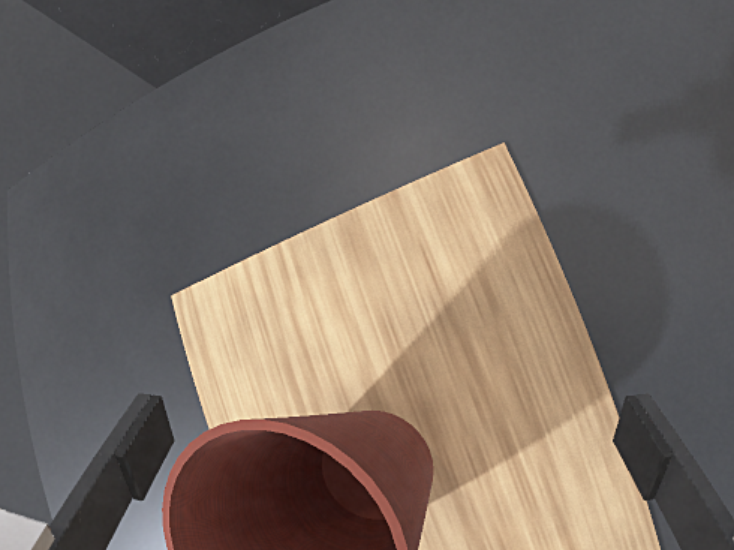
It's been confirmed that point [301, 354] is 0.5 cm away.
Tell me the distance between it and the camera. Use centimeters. I think there's been a mix-up: it looks like 24.8 cm, not 0.5 cm.
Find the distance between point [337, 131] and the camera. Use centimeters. Point [337, 131] sits about 26 cm away.
